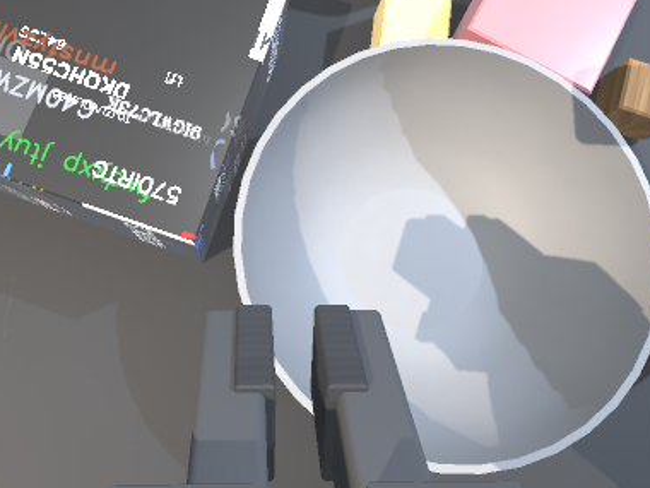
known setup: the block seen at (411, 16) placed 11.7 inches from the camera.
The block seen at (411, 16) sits 11.7 inches from the camera.
